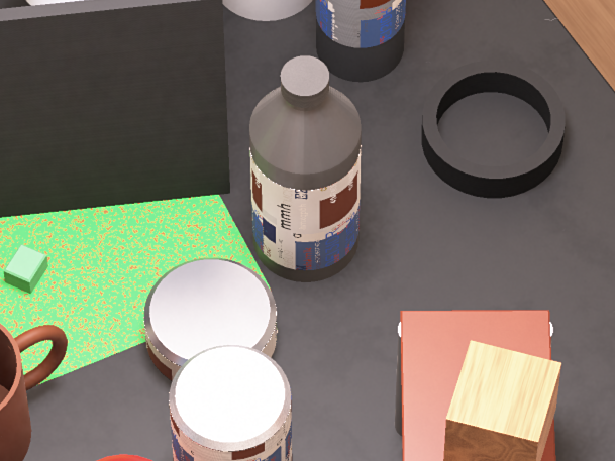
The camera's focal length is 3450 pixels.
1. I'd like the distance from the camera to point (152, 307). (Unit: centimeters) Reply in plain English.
Somewhere near 220 centimeters.
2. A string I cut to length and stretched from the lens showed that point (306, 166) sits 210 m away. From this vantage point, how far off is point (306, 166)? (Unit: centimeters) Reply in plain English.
About 214 centimeters, going by the photo. Is 210 m a typo?
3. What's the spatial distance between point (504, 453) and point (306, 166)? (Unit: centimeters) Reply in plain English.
~24 centimeters
